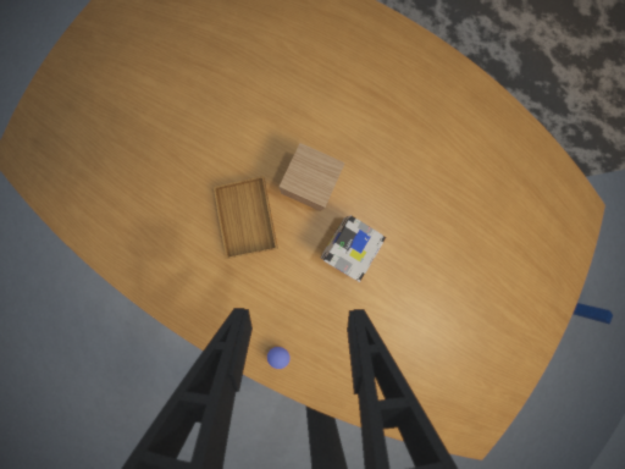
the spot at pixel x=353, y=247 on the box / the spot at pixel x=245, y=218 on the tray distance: 143 mm.
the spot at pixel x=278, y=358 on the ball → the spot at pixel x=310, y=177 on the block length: 226 mm.
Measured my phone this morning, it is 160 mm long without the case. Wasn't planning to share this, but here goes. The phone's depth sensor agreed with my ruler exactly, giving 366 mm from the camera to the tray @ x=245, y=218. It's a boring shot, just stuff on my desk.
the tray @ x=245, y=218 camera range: 366 mm.
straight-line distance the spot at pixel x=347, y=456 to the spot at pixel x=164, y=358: 1115 mm.
